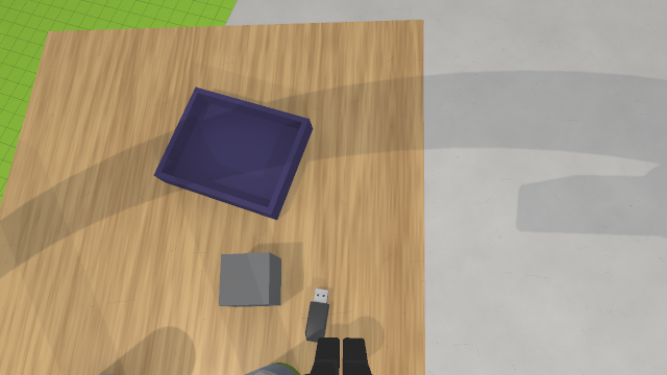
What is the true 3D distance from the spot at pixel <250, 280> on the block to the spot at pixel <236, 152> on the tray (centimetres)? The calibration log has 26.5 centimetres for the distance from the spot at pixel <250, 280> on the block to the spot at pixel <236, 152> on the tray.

26.5 centimeters

